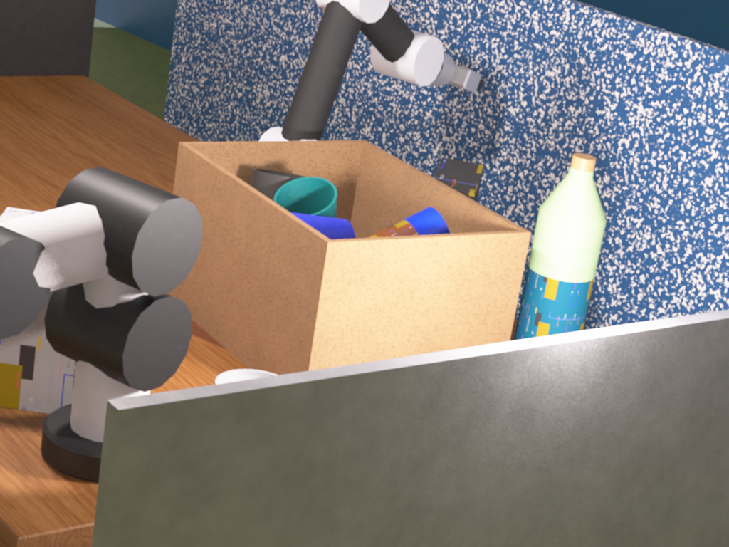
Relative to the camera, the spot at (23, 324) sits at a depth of 5.3 feet.
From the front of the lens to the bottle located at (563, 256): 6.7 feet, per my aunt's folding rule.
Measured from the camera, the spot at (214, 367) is 6.6 feet away.
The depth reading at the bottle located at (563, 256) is 6.7 feet.
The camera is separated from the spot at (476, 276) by 6.5 feet.
